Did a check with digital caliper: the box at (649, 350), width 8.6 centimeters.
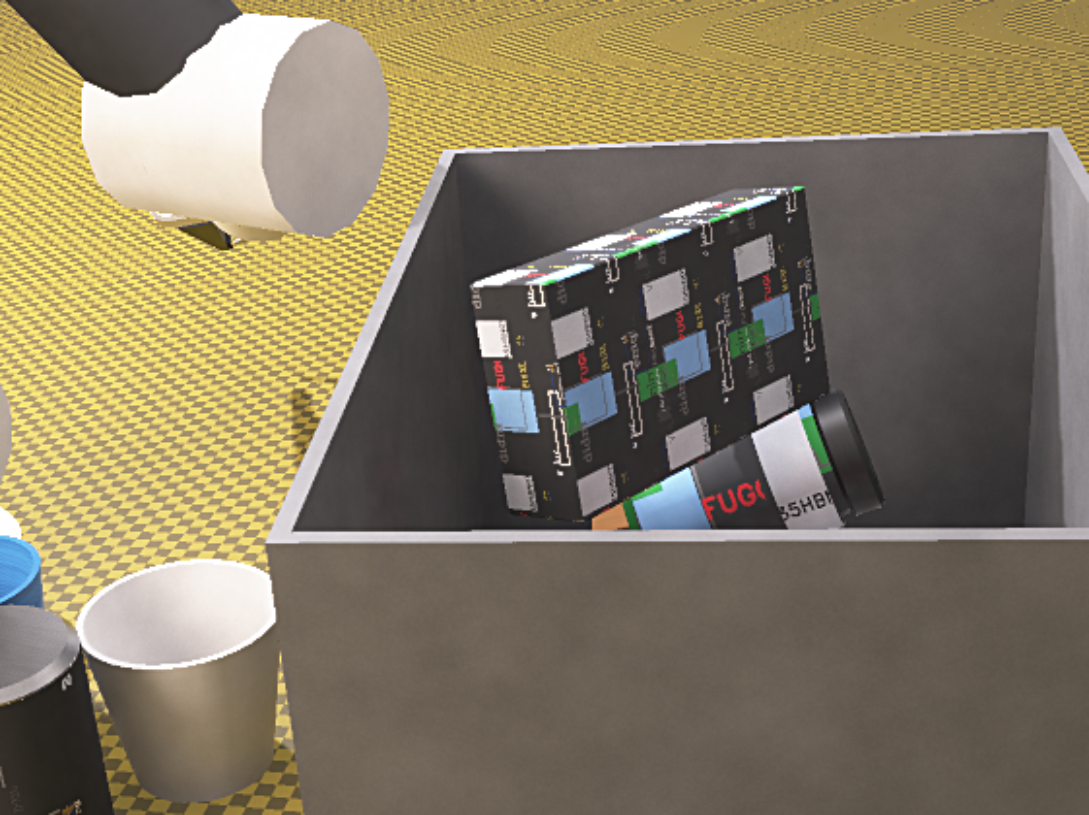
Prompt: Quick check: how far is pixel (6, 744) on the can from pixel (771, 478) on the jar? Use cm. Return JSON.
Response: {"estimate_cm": 29.9}

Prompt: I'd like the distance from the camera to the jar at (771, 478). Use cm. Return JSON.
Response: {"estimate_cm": 69.4}

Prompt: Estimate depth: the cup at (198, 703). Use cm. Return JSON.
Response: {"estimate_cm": 68.6}

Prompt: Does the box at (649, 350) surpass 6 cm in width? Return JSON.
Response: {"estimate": true}

